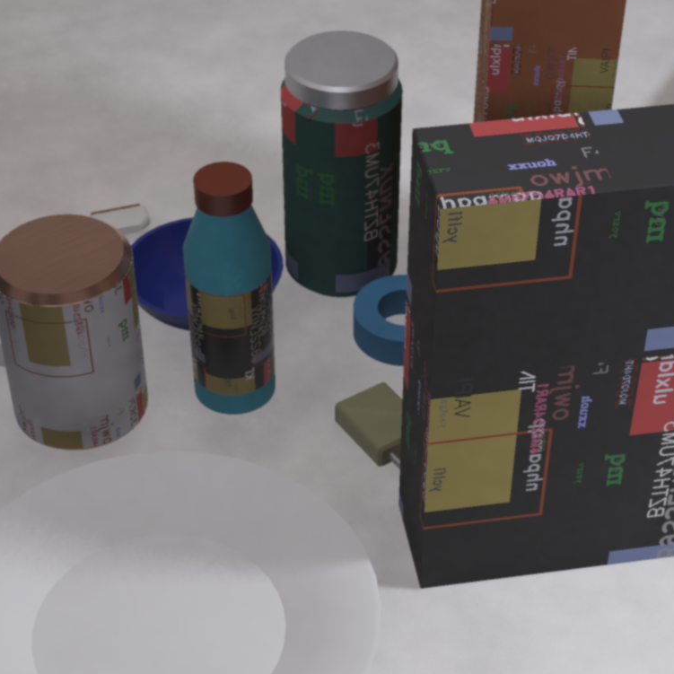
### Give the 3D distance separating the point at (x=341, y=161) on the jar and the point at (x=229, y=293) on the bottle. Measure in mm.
about 113 millimeters

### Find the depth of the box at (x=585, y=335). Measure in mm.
about 697 millimeters

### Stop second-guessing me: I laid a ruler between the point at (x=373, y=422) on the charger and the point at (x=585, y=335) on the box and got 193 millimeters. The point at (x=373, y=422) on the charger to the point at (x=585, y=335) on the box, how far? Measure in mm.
193 millimeters

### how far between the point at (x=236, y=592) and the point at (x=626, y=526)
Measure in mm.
about 196 millimeters

